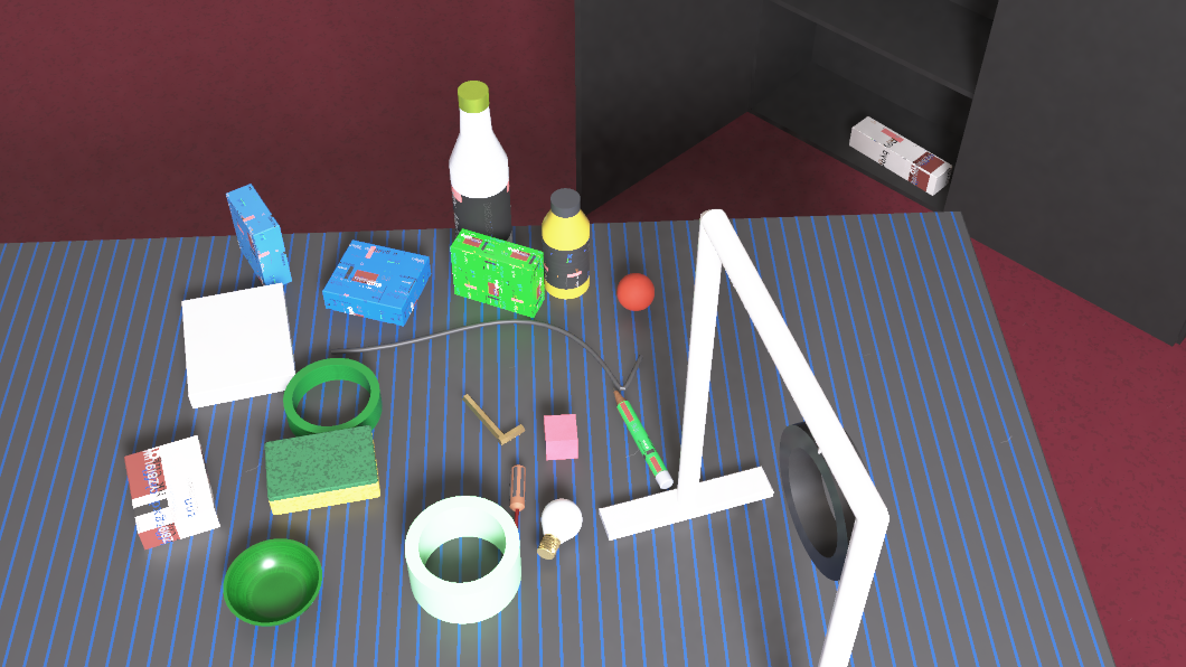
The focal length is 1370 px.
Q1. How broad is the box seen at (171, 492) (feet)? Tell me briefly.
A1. Probably around 0.2 ft.

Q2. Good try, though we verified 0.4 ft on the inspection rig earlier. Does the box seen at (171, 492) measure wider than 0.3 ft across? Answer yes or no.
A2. yes

